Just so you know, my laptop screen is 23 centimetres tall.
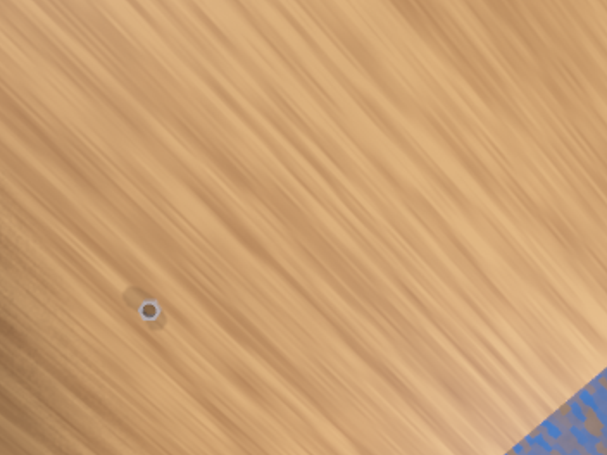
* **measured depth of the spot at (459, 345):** 28 centimetres
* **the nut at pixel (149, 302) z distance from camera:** 25 centimetres
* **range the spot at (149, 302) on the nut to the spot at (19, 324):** 7 centimetres
